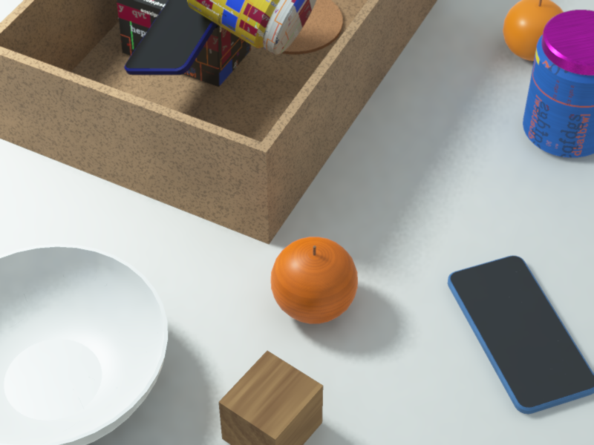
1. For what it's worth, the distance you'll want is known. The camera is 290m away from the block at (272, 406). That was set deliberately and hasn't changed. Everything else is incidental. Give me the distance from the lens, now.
About 0.951m, going by the photo. Is 290m a typo?
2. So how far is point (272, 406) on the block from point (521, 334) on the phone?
approx. 0.237m
